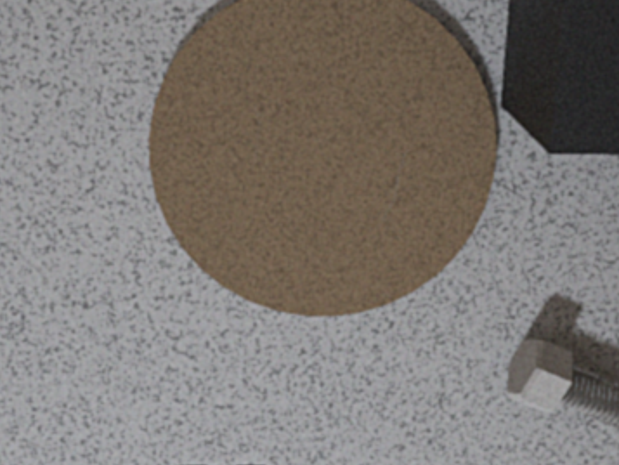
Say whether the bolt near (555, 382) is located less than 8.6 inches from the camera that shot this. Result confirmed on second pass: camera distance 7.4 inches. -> yes
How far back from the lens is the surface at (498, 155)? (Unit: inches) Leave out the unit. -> 7.3
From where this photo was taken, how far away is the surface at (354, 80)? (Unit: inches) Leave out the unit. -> 7
